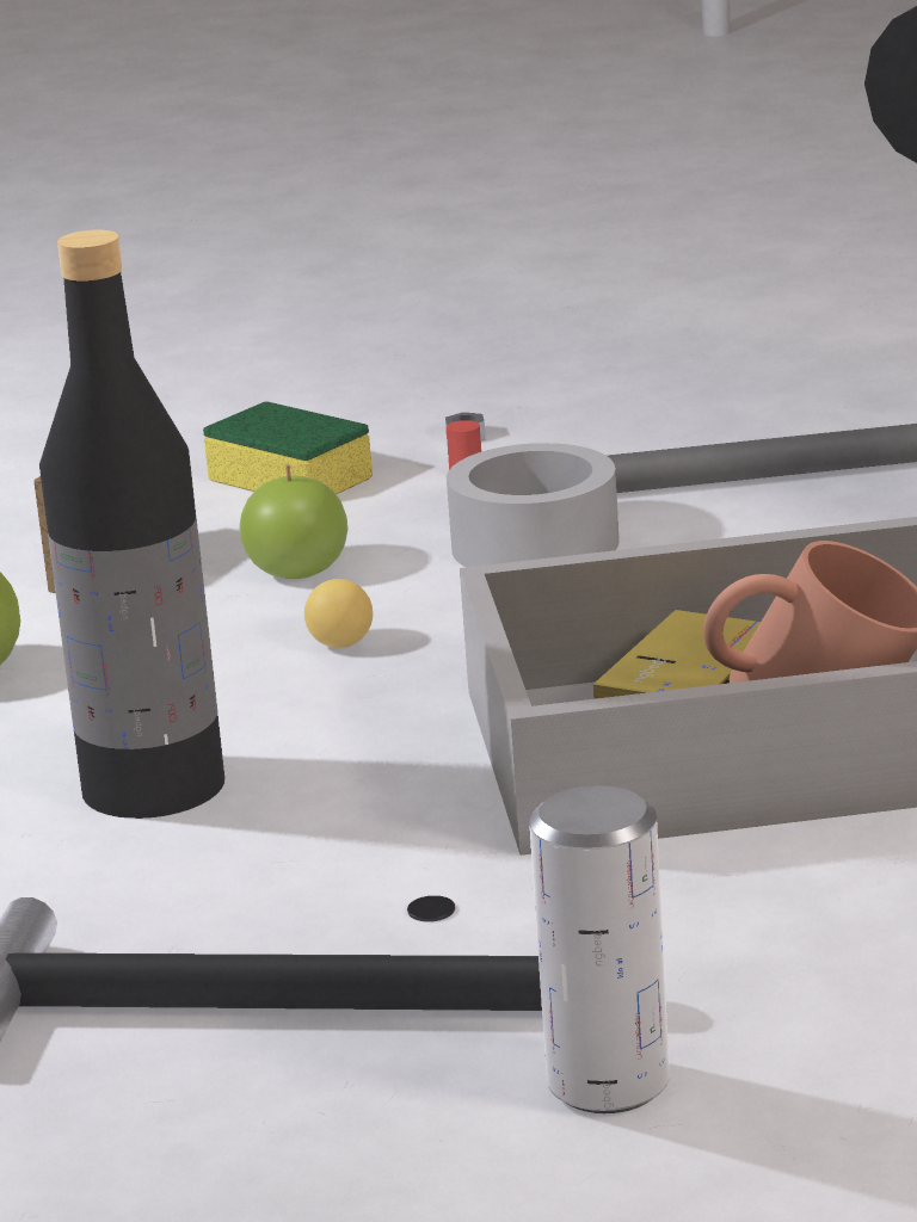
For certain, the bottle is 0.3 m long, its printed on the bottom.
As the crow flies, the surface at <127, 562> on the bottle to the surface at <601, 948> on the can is 0.4 m.
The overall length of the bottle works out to 0.3 m.
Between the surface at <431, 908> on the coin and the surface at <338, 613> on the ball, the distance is 0.3 m.
